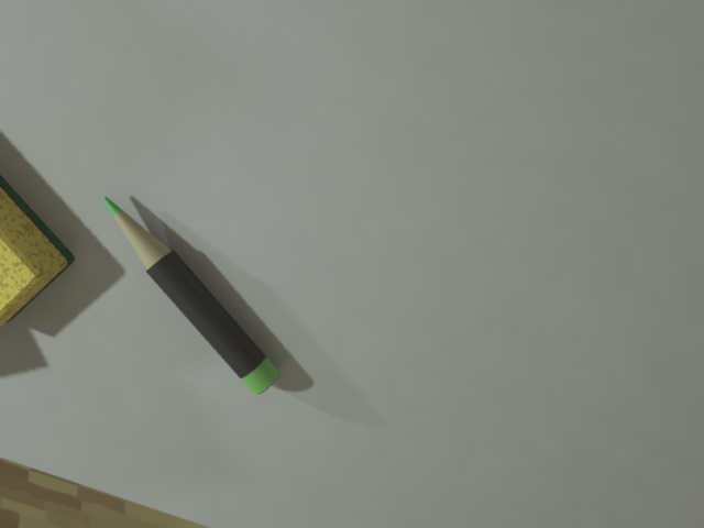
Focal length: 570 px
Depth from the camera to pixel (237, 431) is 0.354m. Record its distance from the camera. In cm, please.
Pixel (237, 431) sits 35.4 cm from the camera.
